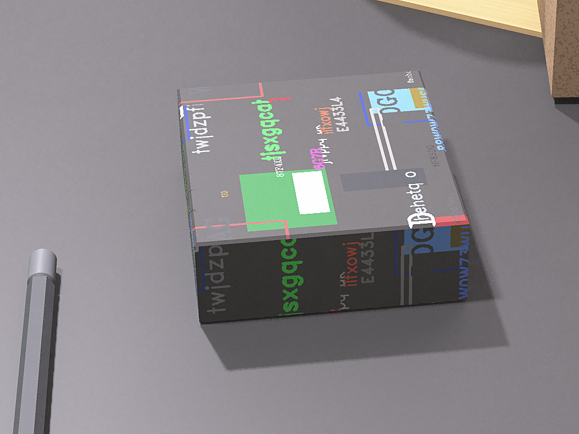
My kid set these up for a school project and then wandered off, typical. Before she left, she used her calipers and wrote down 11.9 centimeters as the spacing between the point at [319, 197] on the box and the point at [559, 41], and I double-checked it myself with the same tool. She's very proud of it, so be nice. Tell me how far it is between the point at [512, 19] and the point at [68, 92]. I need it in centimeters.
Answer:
15.5cm
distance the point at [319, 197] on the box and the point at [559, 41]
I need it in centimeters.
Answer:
11.9cm
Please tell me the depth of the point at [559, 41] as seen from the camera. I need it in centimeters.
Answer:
Depth: 60.3cm.
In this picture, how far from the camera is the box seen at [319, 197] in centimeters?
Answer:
Depth: 52.7cm.
